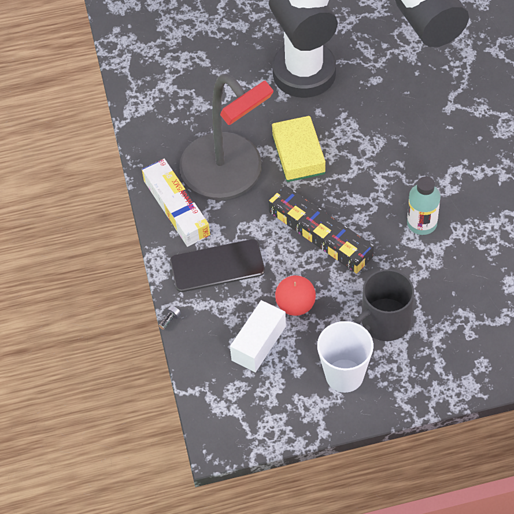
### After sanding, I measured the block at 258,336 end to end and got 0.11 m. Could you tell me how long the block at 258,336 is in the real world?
0.11 m

